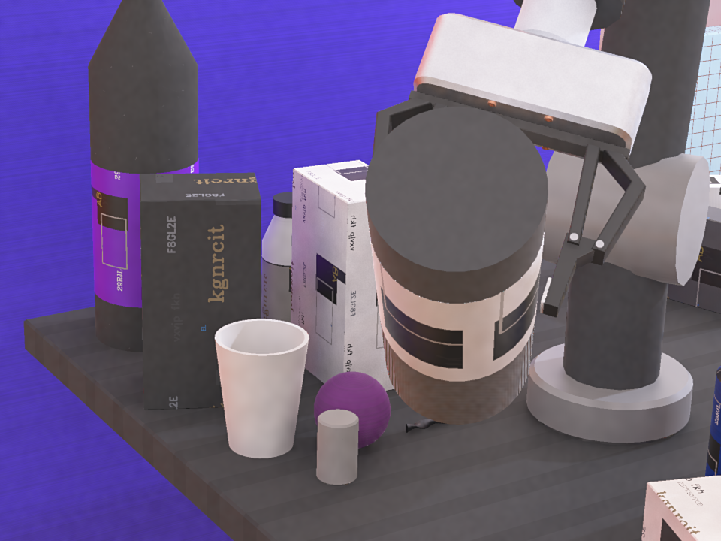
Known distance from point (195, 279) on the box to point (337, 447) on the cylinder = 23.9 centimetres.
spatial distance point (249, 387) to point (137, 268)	29.1 centimetres
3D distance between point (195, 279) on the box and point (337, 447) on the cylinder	23.9 centimetres
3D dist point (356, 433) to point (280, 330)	14.6 centimetres
